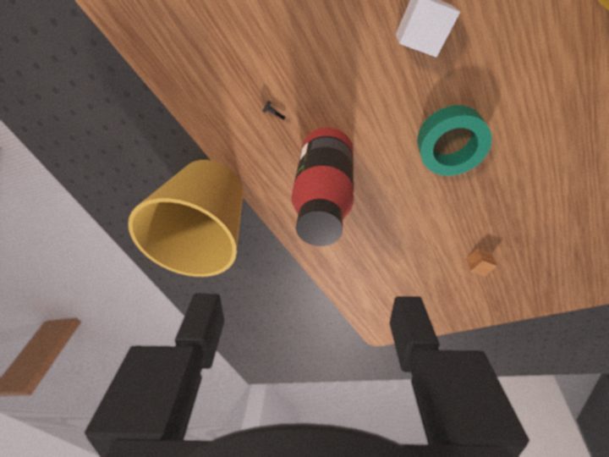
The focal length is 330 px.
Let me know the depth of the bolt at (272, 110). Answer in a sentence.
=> It's 258 millimetres away.
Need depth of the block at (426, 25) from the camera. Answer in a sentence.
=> It's 194 millimetres away.
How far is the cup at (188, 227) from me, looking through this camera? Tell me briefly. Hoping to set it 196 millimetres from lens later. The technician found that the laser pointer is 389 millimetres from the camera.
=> Close to 319 millimetres.
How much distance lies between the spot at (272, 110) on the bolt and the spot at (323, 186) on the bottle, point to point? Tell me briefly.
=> Around 87 millimetres, point to point.
